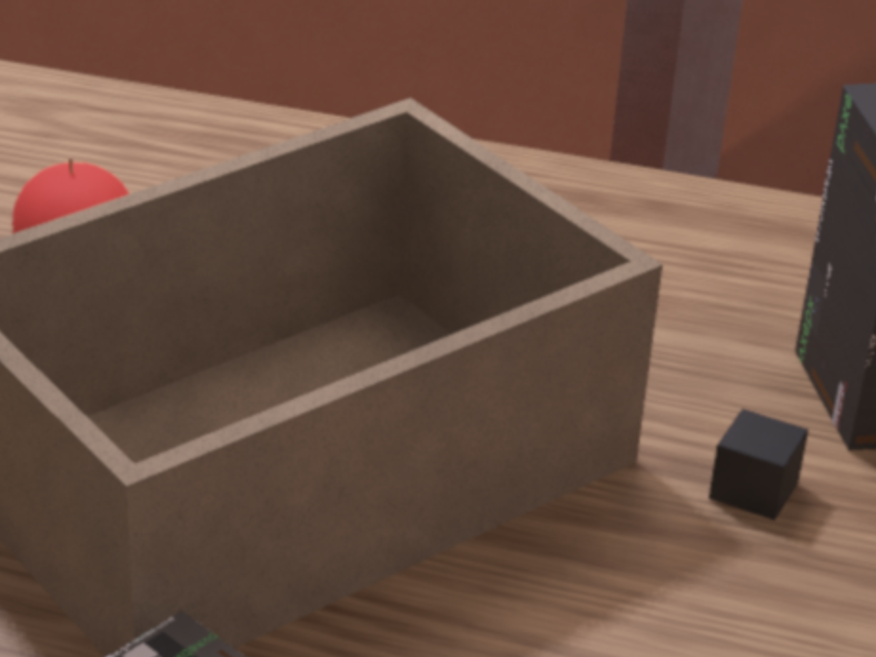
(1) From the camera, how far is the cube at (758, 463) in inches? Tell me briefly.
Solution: Approximately 41 inches.
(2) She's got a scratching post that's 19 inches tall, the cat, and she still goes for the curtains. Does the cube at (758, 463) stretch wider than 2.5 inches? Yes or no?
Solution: no
